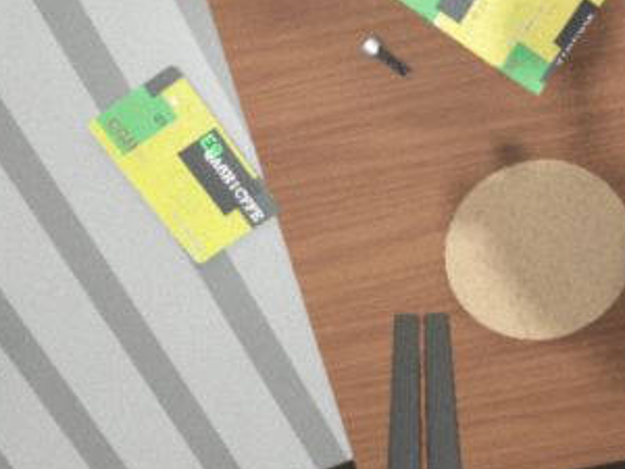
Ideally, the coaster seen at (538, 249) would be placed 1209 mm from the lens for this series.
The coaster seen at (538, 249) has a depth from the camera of 279 mm.
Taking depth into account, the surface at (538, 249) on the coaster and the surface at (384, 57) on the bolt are 122 mm apart.
